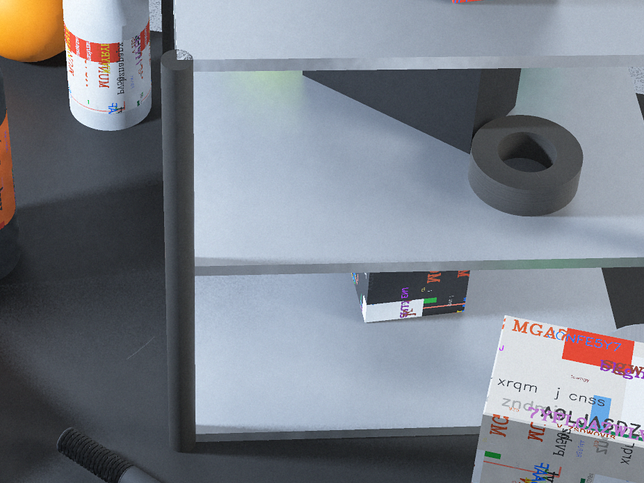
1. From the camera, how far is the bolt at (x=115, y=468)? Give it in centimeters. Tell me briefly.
98.1cm or so.
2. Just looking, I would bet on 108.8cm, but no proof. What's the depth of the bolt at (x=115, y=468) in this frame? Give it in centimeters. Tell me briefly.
Maybe 98.1cm.
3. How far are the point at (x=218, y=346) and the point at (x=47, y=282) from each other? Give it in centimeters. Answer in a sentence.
The distance is about 12cm.
